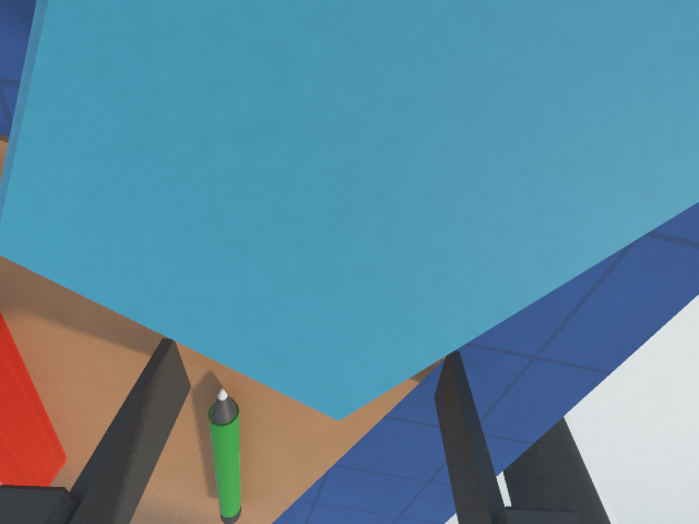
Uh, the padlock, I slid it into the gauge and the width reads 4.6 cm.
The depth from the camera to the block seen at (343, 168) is 2.3 cm.
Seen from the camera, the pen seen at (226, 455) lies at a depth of 13.6 cm.
